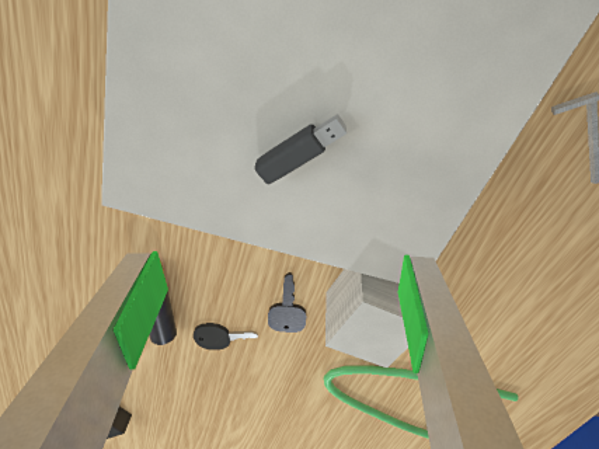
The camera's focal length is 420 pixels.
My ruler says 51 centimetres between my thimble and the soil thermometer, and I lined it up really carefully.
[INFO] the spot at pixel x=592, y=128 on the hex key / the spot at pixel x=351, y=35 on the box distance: 13.2 centimetres
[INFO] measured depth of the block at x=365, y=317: 23.4 centimetres
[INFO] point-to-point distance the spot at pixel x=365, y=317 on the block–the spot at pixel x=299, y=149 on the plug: 10.6 centimetres
